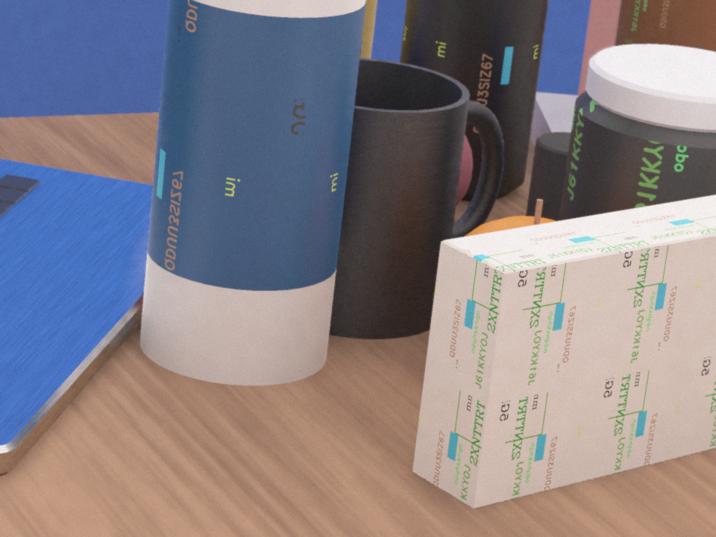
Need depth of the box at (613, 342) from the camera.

0.996 m

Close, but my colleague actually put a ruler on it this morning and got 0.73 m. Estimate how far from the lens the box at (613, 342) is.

0.73 m

